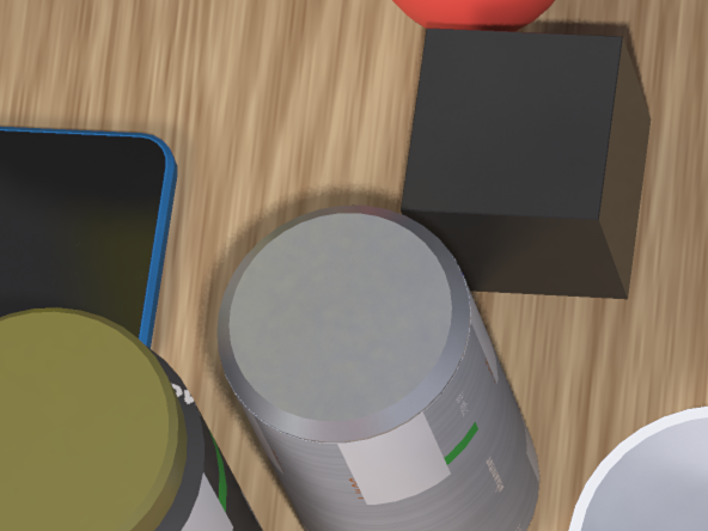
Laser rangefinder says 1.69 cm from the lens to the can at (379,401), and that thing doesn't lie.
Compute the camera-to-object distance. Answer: That 1.69 cm doesn't fit this picture. I'd estimate 1.69 metres.
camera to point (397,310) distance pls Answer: That's 1.7 metres.
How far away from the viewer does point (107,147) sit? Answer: Approximately 1.86 metres.
